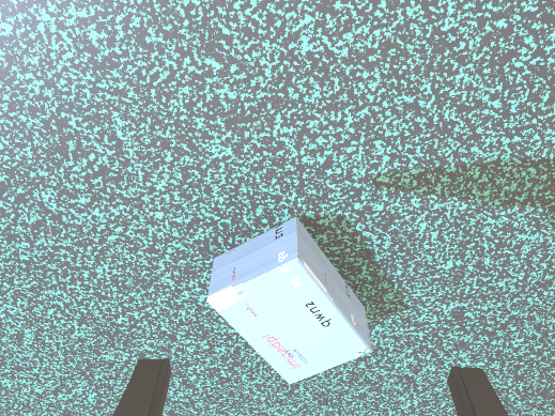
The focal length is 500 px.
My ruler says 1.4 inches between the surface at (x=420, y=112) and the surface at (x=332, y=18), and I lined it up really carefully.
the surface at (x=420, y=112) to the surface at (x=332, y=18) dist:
1.4 inches
